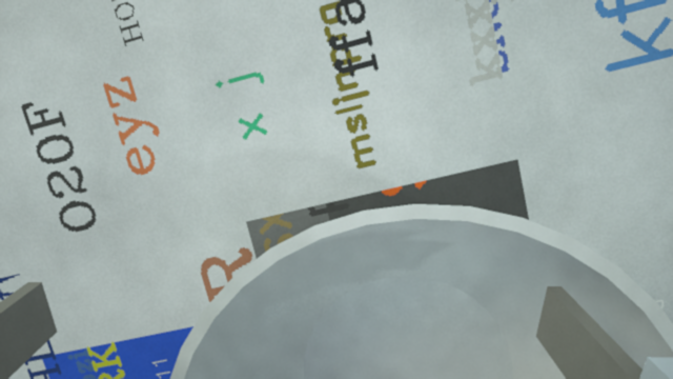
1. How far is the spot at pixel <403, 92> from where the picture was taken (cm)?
roughly 10.6cm
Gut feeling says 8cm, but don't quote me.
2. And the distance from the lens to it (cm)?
roughly 10.6cm
